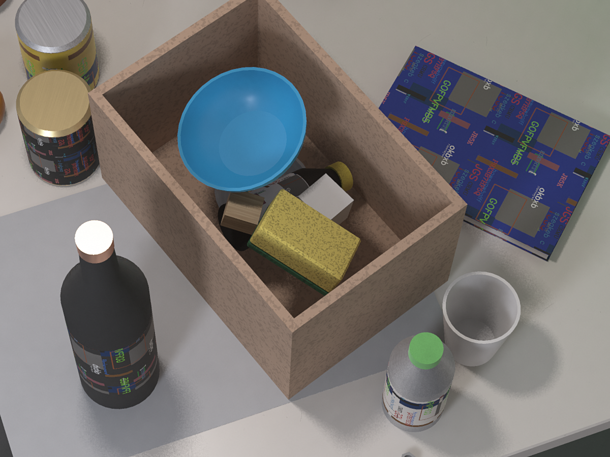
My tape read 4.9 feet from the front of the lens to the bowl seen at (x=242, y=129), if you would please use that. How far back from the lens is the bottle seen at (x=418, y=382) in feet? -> 4.6
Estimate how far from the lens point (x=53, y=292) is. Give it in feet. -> 5.1
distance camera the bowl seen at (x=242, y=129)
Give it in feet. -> 4.9
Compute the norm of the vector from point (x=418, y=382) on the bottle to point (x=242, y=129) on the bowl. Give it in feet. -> 0.9
